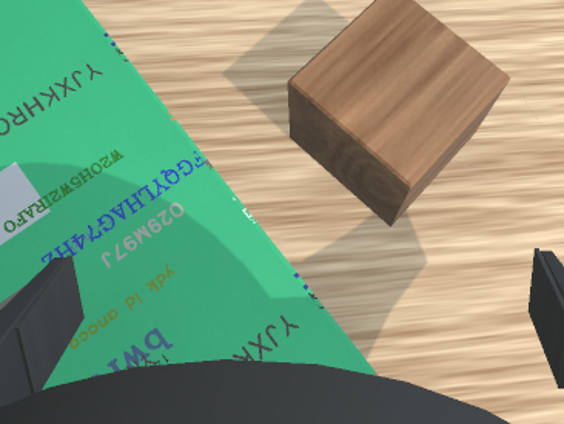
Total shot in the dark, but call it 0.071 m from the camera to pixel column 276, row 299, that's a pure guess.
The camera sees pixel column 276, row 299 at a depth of 0.141 m.
